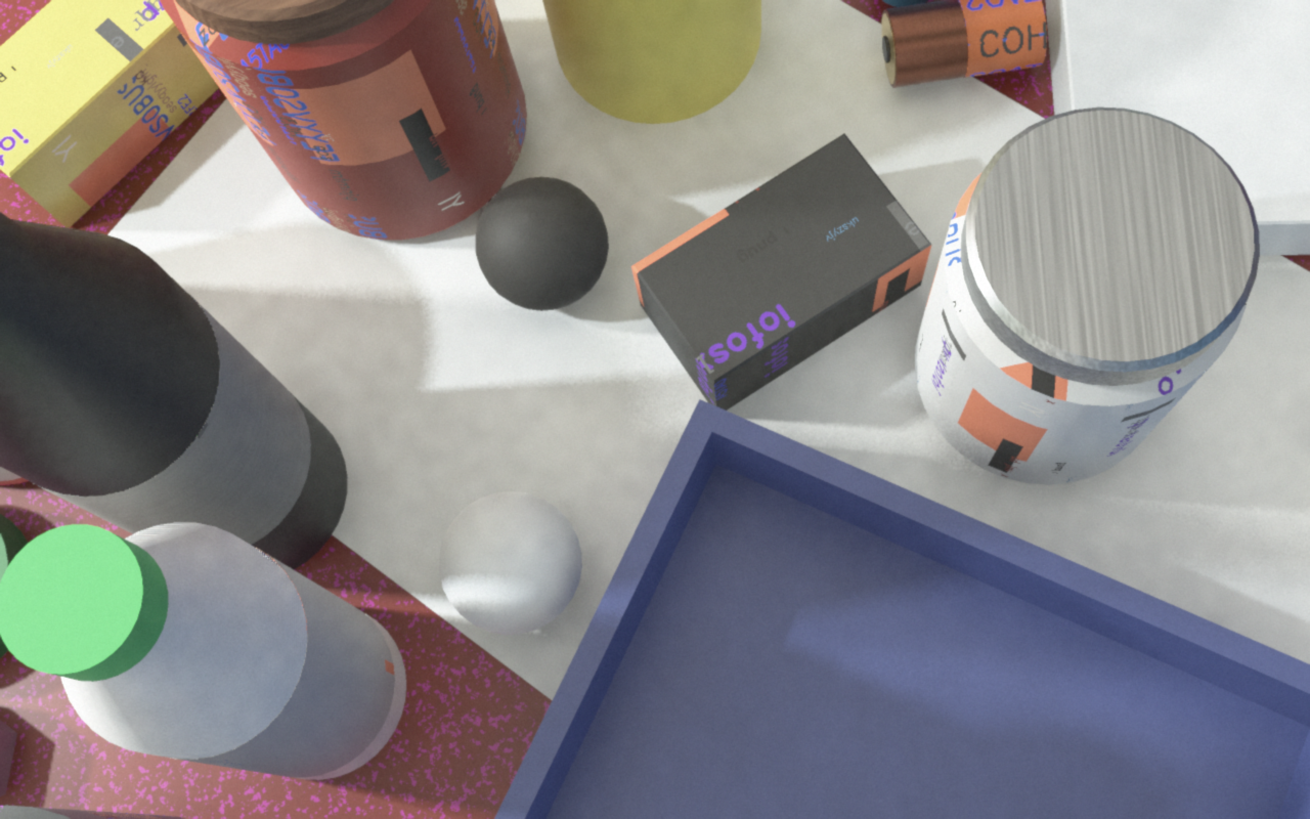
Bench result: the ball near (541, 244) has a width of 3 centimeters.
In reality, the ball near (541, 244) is 3 centimeters wide.
